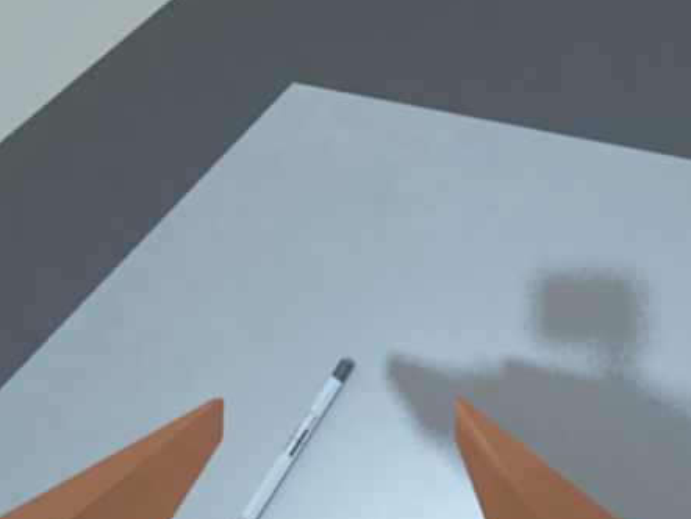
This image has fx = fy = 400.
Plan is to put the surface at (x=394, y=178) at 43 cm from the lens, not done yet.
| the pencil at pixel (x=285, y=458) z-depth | 26 cm |
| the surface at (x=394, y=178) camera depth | 35.8 cm |
